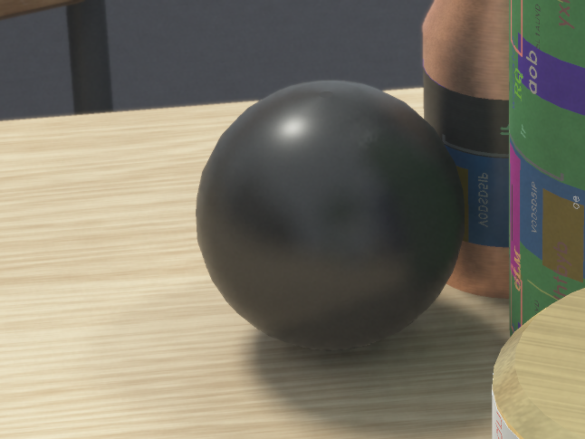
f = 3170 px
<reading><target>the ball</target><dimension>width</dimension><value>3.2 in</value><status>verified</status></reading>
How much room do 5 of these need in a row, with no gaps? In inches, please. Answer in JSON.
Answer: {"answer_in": 16}
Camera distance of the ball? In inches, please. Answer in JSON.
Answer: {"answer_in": 36.8}
